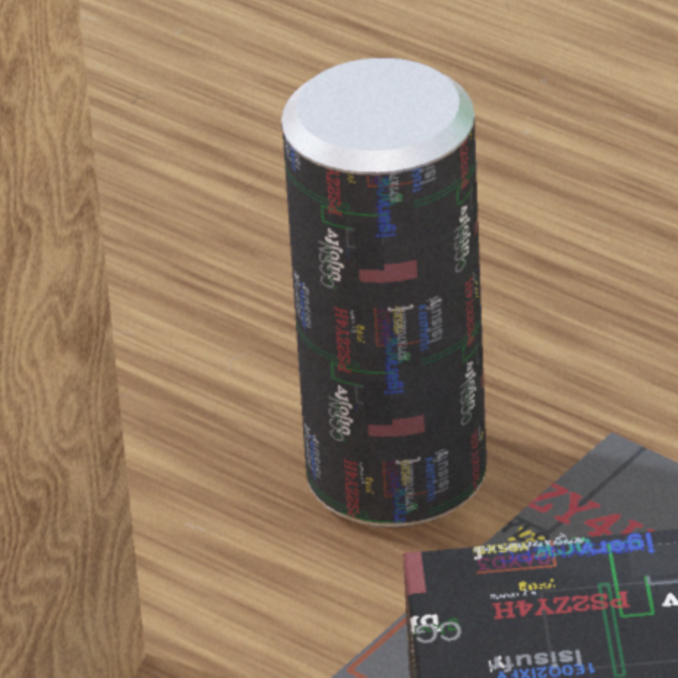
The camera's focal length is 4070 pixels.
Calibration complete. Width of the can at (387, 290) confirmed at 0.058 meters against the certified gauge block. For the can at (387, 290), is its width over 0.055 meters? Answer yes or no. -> yes
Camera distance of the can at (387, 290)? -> 1.265 meters
